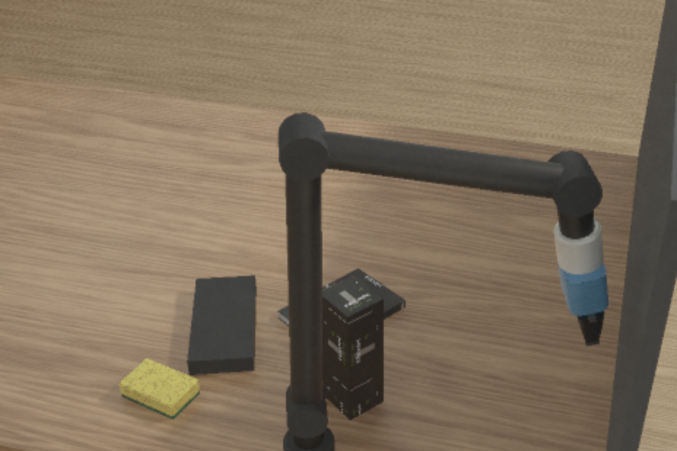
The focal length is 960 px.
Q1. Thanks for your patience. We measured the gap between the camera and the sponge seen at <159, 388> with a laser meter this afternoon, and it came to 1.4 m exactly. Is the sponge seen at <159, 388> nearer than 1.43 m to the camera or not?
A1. Yep

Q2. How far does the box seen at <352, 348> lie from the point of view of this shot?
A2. Approx. 1.31 m

